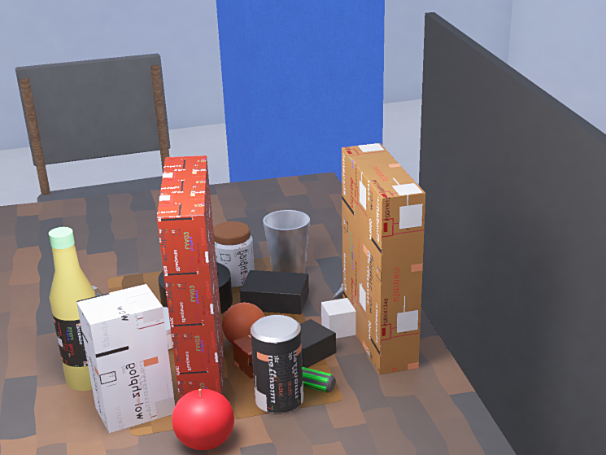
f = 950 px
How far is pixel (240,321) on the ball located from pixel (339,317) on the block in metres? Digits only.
0.15

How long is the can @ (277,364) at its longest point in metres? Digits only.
0.13

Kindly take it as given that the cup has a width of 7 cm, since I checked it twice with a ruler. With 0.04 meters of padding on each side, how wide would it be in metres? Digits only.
0.15

